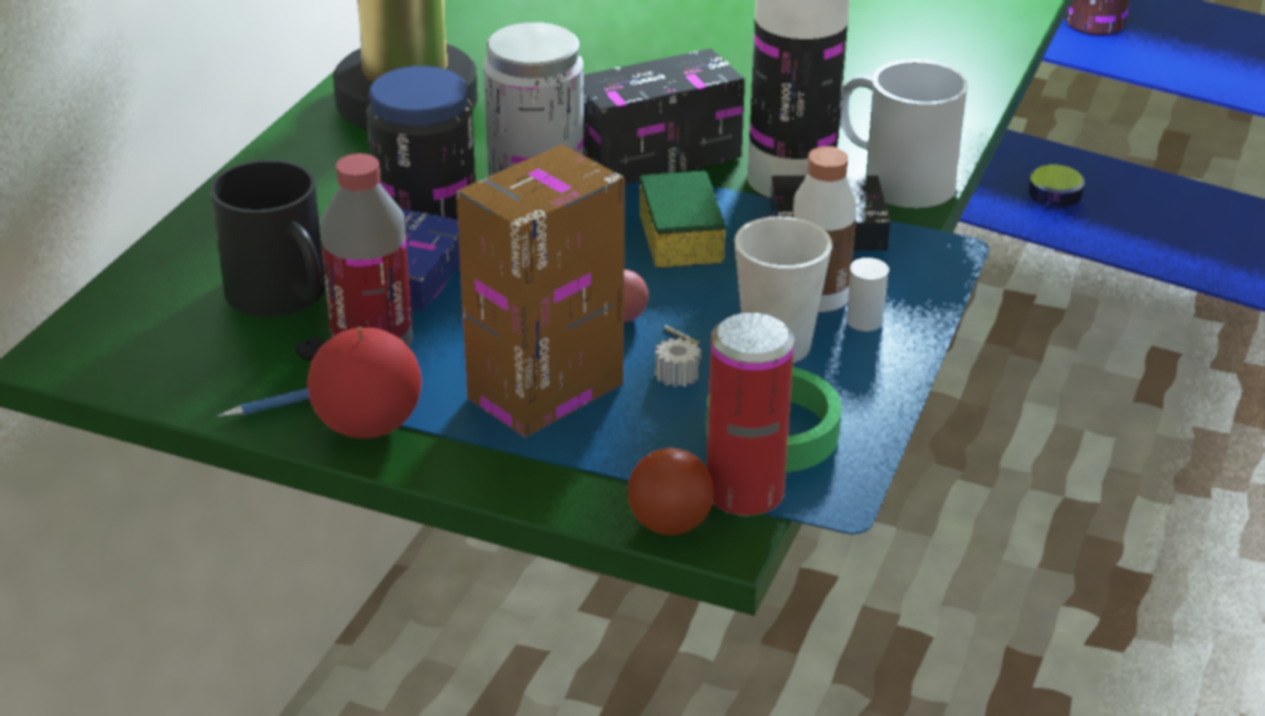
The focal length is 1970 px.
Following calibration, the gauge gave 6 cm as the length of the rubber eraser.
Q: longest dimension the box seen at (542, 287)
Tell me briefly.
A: About 19 cm.
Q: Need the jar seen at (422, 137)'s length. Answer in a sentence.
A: I'd say 12 cm.
